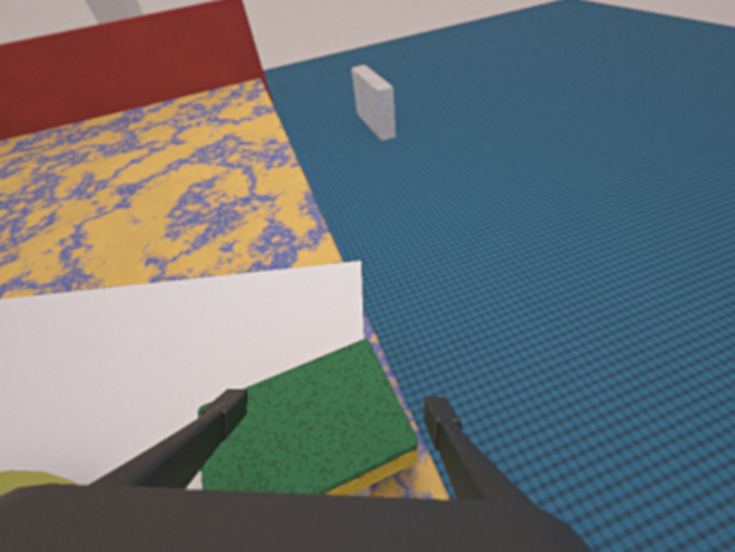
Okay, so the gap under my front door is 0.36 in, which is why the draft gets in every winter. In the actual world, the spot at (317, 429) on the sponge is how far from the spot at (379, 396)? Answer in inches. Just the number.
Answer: 1.5
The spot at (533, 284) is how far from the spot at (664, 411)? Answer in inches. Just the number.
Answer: 22.5
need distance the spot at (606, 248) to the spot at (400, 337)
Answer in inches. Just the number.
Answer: 39.4
